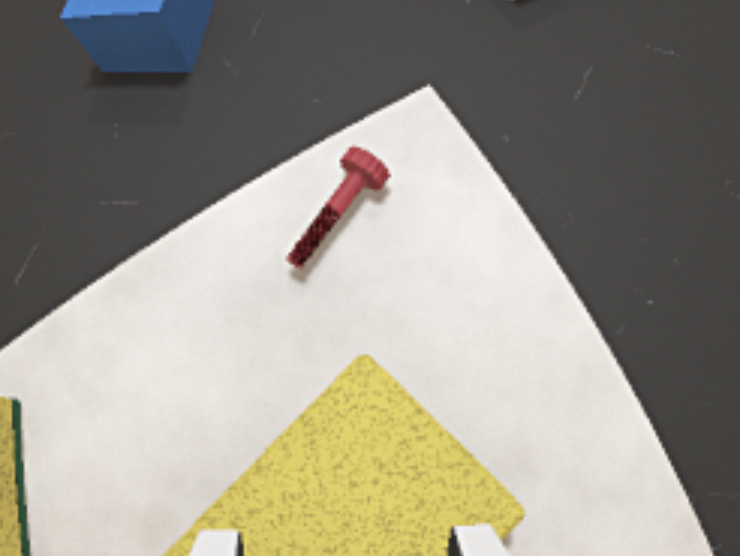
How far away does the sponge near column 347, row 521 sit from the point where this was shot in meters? 0.18
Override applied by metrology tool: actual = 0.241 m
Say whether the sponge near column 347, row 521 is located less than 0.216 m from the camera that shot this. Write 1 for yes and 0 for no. 0
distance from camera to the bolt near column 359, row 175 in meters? 0.308
